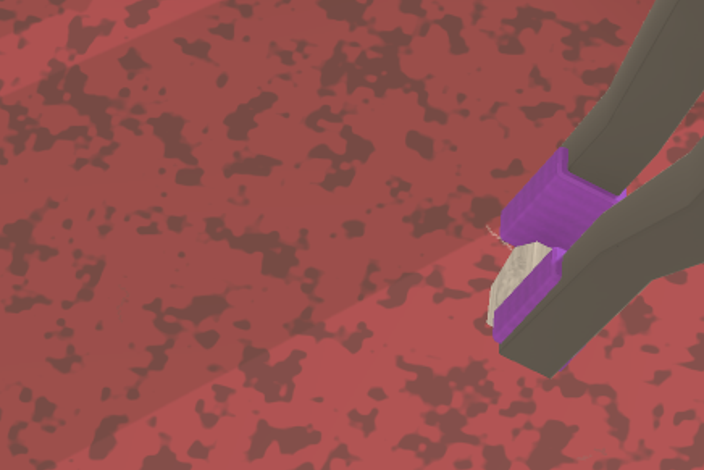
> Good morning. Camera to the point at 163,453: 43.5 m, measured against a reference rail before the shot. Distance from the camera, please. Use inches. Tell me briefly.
That 43.5 m doesn't fit this picture. I'd estimate 43.5 inches.
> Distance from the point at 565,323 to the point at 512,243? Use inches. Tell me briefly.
They're about 1 inch apart.
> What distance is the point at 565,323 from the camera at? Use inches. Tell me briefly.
Roughly 26.8 inches from the viewpoint.
